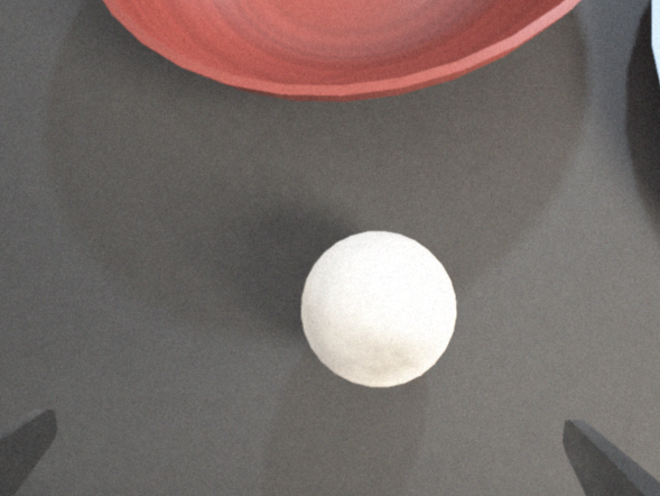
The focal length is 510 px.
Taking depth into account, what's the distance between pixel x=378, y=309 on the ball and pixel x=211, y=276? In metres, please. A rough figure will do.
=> About 0.07 m
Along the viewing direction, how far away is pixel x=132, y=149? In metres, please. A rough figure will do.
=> About 0.18 m
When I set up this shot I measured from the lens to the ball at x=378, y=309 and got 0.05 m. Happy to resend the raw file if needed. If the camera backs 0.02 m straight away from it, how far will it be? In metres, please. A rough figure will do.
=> 0.07 m
